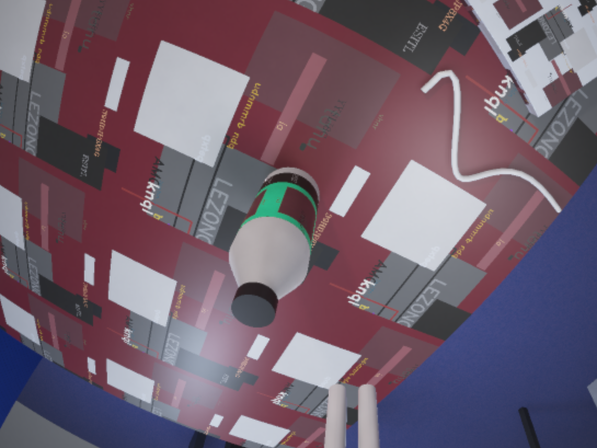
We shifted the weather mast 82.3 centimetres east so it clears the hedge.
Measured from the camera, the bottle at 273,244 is 25.8 centimetres away.
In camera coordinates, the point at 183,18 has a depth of 30.6 centimetres.
